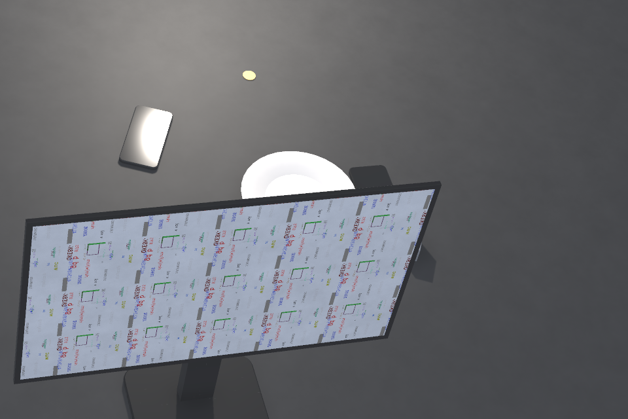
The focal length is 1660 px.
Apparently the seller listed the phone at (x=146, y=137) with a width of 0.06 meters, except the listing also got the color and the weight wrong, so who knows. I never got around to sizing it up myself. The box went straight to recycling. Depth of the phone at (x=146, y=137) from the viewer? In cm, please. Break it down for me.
Actual size ≈ 7.2 cm
Edges: (128, 132), (164, 143)
Apparent size = √((164 - 128)² + (143 - 132)²) = 38 px
Depth = focal length × actual size / apparent size = 1660 × 7.2 / 38 = 314.5 cm
